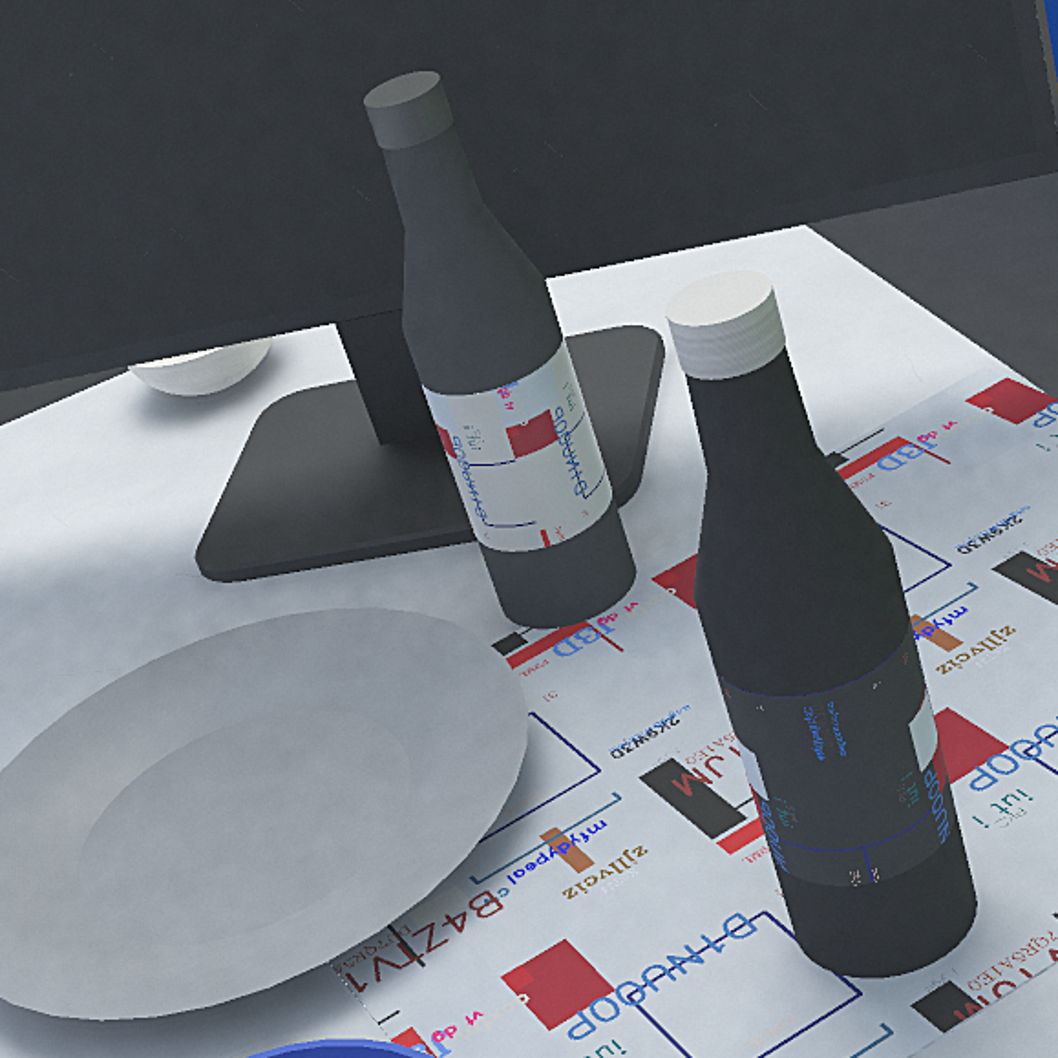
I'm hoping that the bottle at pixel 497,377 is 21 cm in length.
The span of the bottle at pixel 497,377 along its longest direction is 24 cm.
